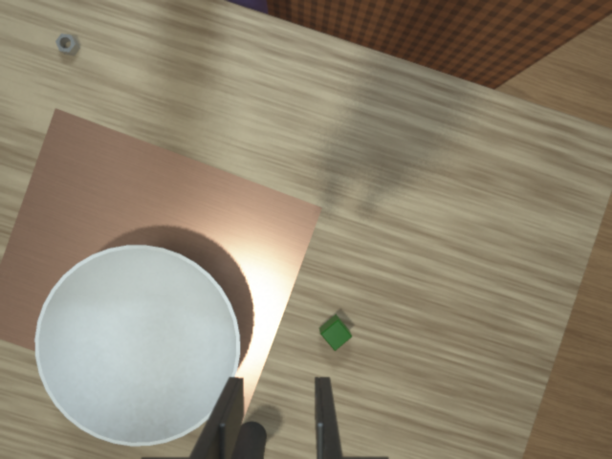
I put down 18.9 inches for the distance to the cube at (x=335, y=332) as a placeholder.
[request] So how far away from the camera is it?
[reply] approximately 13.8 inches
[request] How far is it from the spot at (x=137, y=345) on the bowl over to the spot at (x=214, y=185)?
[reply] approximately 6.8 inches
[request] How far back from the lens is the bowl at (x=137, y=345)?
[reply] approximately 14.4 inches
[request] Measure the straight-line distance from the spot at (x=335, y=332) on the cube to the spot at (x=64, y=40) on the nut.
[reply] approximately 14.7 inches
